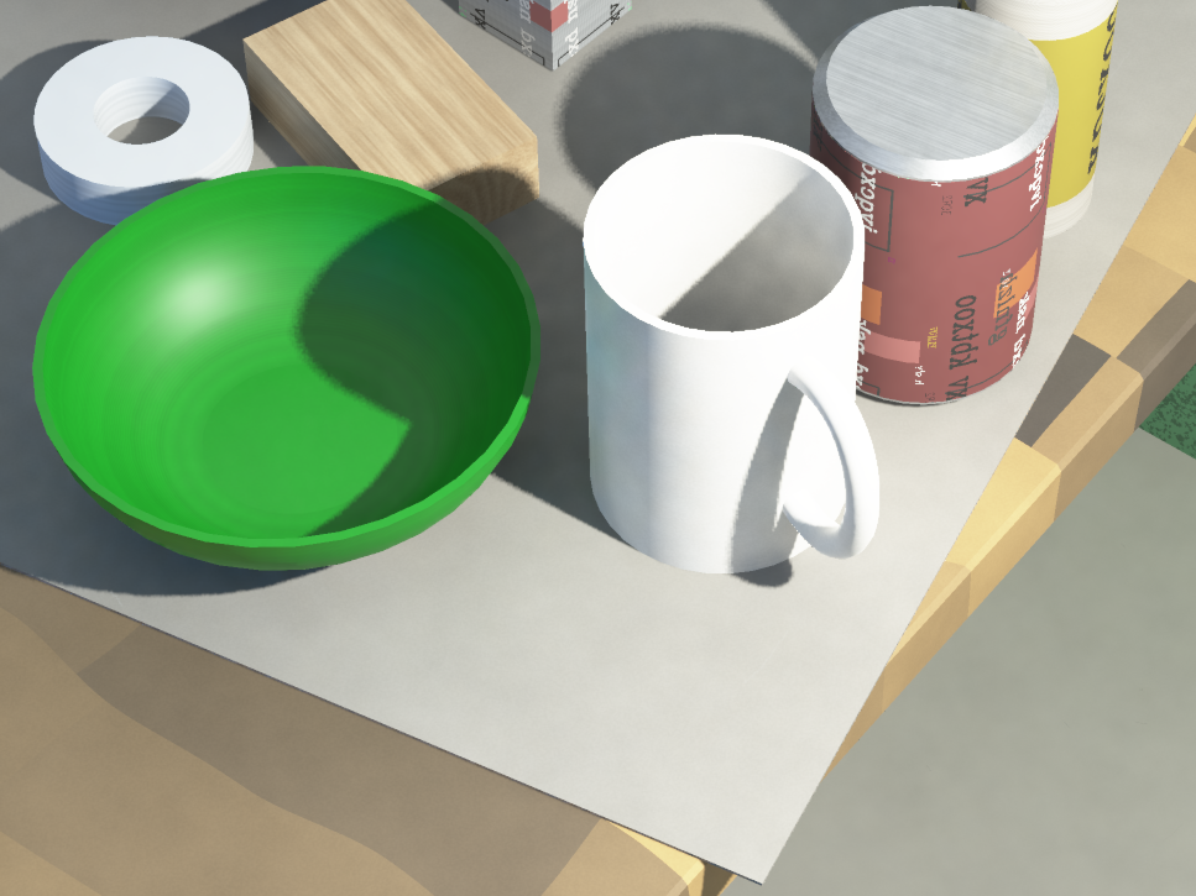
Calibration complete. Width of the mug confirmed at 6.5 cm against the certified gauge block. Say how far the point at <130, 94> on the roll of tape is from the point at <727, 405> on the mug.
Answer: 23.5 cm
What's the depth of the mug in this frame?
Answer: 80 cm
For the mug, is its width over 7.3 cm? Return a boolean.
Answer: false
